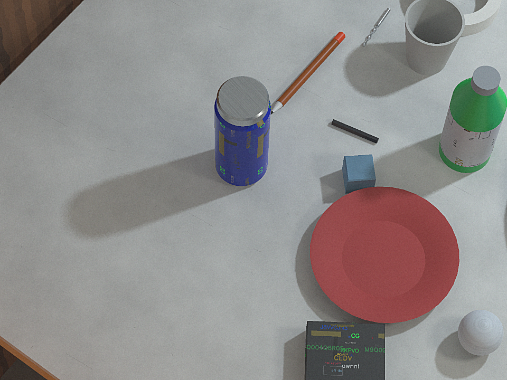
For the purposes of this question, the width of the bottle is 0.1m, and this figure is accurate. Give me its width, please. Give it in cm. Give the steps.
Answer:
Physical size ~ 10.0 cm, as given
Answer: 10.0 cm
